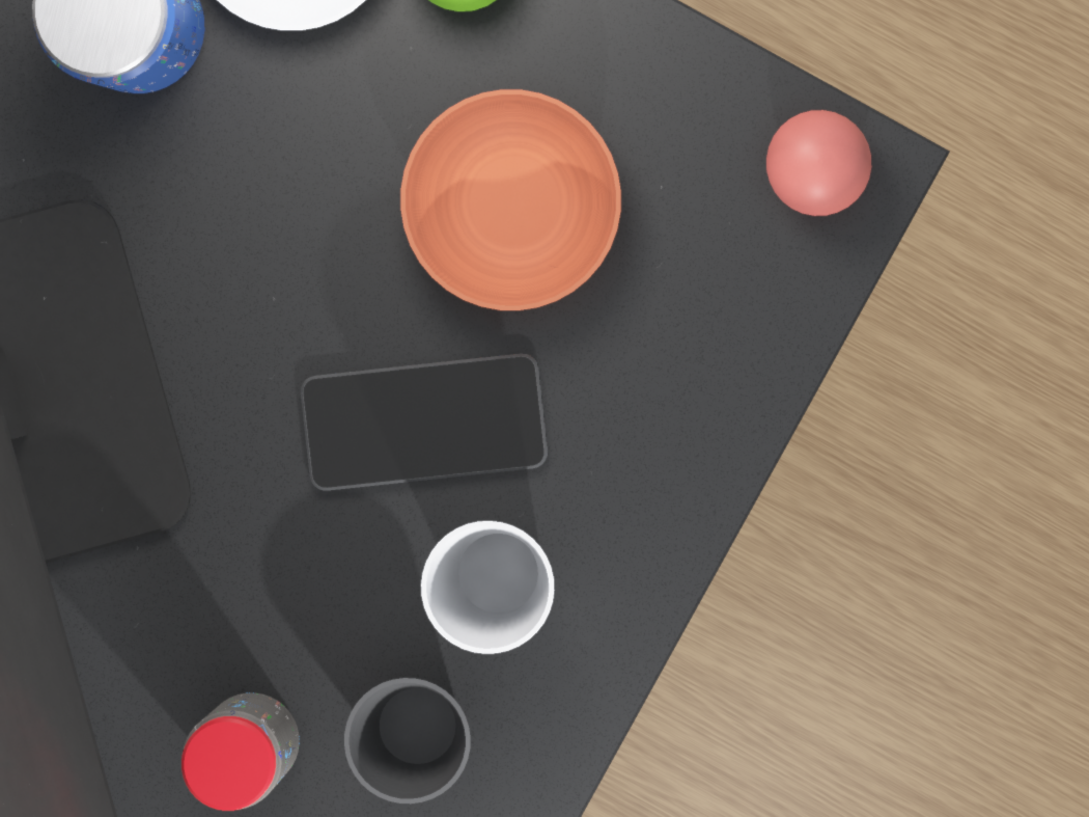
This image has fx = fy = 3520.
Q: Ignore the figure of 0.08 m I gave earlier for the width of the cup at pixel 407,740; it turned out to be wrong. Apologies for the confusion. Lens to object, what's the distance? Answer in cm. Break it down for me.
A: Actual size ~ 8.0 cm
Edge pixels: (344, 740), (470, 740)
Size in pixels = 470 - 344 = 126 px
Distance = focal length * actual size / size in pixels = 3520 * 8.0 / 126 = 223.5 cm
